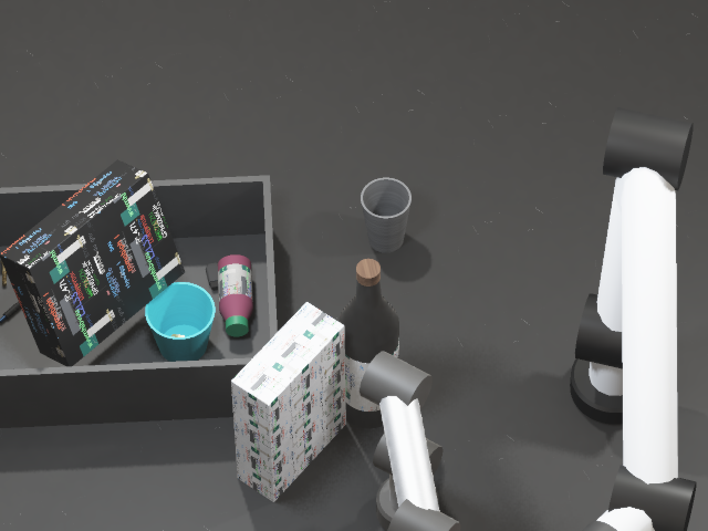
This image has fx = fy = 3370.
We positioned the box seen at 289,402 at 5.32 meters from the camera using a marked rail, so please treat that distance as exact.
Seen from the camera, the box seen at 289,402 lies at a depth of 5.32 meters.
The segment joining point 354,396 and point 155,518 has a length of 0.38 meters.
